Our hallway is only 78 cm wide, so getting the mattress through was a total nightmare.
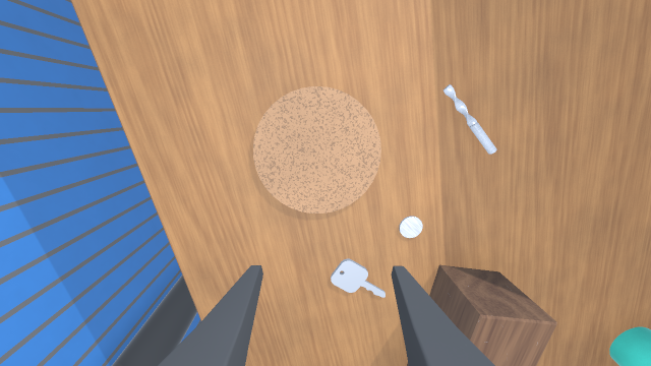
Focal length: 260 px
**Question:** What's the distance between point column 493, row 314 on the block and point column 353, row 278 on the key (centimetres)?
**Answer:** 10 cm

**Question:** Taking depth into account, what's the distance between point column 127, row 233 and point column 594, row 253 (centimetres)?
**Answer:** 83 cm

